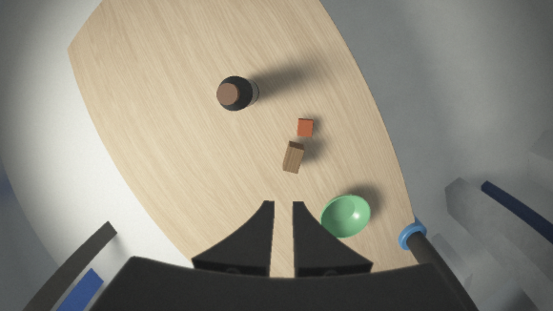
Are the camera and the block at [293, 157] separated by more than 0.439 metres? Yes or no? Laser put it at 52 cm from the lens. Yes.
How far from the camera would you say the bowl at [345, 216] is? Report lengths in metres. 0.63 metres from the camera.
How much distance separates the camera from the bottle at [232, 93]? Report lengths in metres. The camera is 0.365 metres from the bottle at [232, 93].
